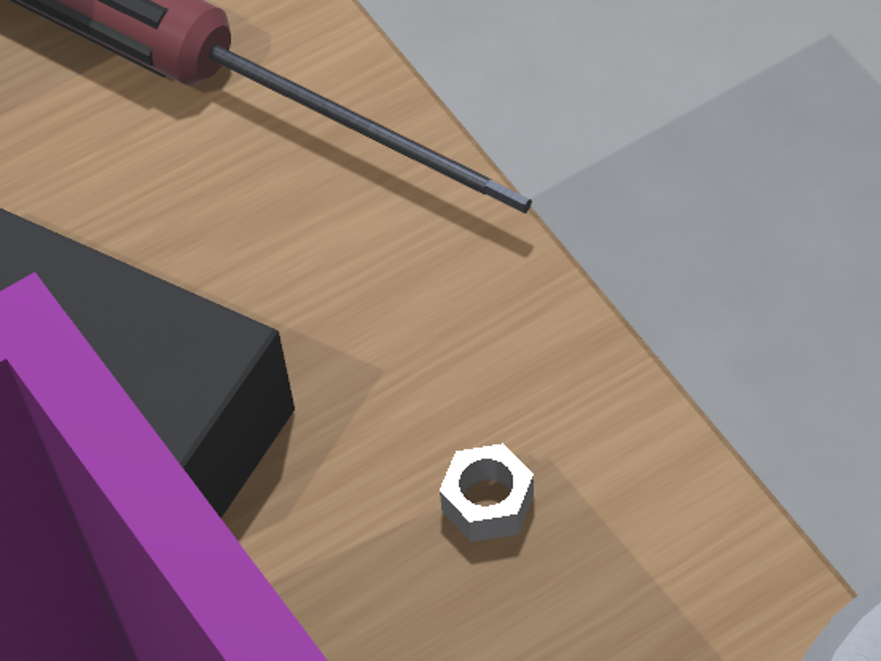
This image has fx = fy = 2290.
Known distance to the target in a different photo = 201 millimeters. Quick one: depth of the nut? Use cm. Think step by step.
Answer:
Actual span ~ 1.8 cm
Edges: (442, 500), (533, 485)
Span in pixels = sqrt((533 - 442)**2 + (500 - 485)**2) = 92 px
Distance = focal length * actual span / span in pixels = 2290 * 1.8 / 92 = 44.8 cm
